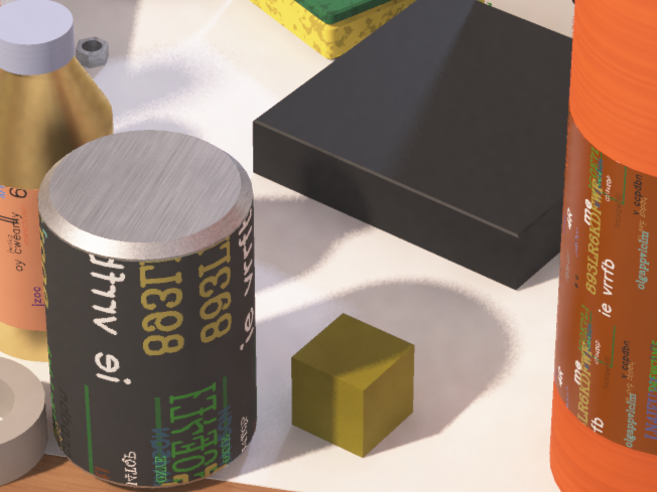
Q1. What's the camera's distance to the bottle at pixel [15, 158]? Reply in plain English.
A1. Around 1127 millimetres.

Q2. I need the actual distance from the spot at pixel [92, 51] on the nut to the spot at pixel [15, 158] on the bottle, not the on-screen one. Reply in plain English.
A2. About 217 millimetres apart.

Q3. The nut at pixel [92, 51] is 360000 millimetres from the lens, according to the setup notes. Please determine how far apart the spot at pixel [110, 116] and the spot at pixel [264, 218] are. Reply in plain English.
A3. Approximately 126 millimetres.

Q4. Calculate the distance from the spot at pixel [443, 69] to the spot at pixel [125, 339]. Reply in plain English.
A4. Just about 262 millimetres.

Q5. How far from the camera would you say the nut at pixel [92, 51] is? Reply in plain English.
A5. That 360000 millimetres doesn't fit this picture. I'd estimate 1337 millimetres.

